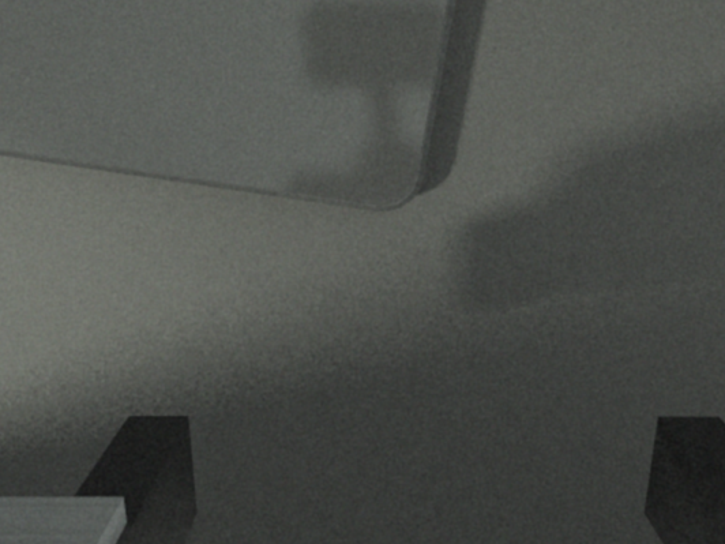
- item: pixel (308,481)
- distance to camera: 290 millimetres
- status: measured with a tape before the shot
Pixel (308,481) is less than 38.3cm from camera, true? Yes
